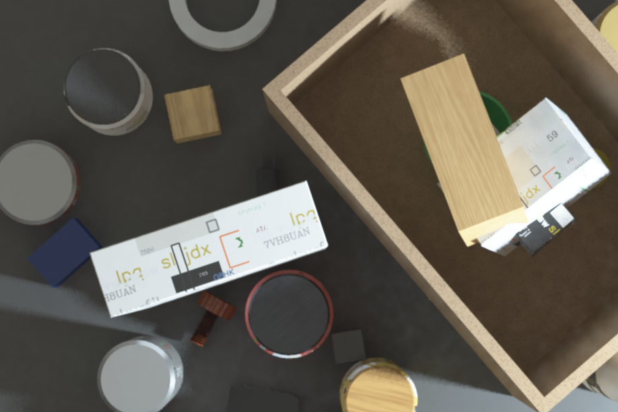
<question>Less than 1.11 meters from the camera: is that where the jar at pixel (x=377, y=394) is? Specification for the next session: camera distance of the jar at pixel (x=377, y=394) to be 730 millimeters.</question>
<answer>no</answer>
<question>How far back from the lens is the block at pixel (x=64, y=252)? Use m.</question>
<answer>1.67</answer>
